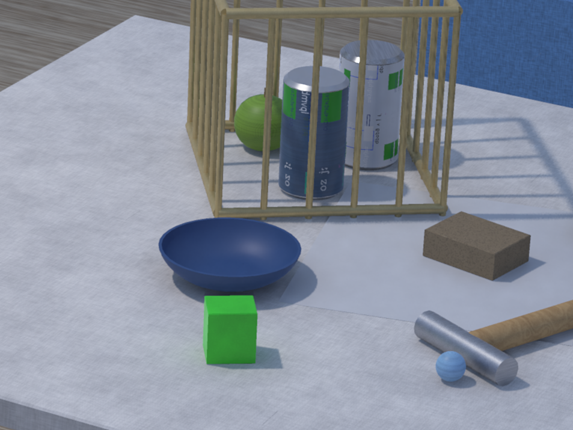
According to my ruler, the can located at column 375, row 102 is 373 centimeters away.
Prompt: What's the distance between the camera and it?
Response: 373 centimeters.

